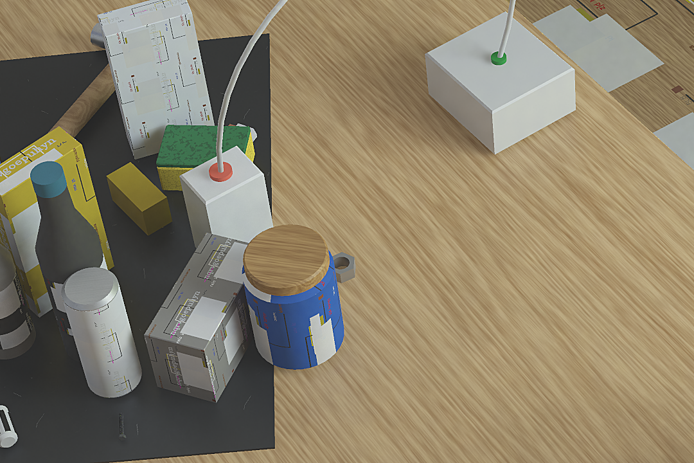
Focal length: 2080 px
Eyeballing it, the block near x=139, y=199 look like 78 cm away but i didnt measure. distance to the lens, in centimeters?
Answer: 210
